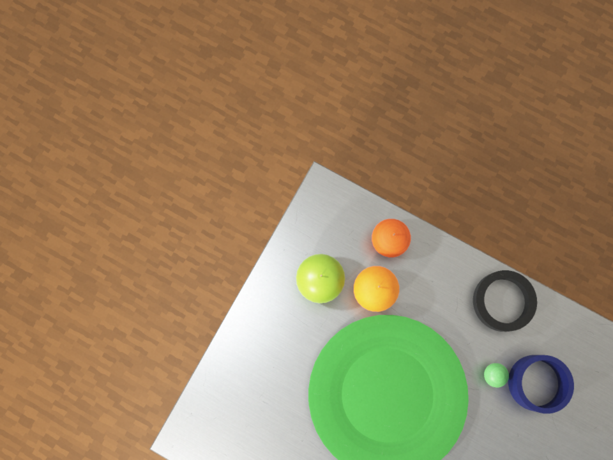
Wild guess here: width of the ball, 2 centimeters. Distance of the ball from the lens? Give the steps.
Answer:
Real size ≈ 3.9 cm
Edge pixels: (484, 375), (508, 375)
Size in pixels = 508 - 484 = 24 px
Focal length ≈ 700 px
Distance = focal length × real size / size in pixels = 700 × 3.9 / 24 = 113.8 cm
